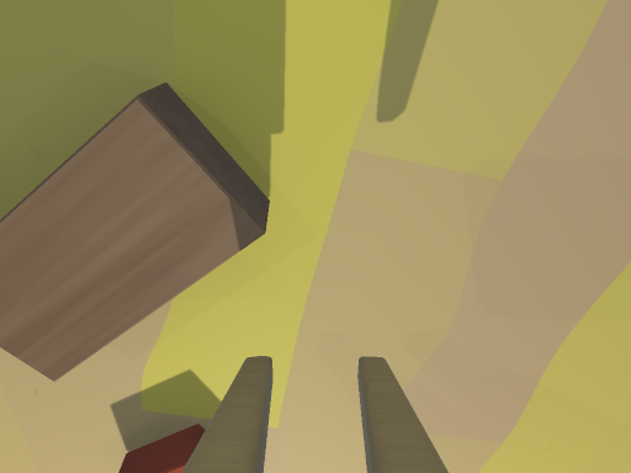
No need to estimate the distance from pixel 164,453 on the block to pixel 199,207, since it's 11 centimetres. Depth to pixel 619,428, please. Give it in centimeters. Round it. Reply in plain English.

It's 17 centimetres away.

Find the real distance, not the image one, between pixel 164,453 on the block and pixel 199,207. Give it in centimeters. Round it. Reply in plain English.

According to the information above, 11 centimetres.

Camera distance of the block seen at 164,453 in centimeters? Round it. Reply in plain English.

The camera is 15 centimetres from the block seen at 164,453.

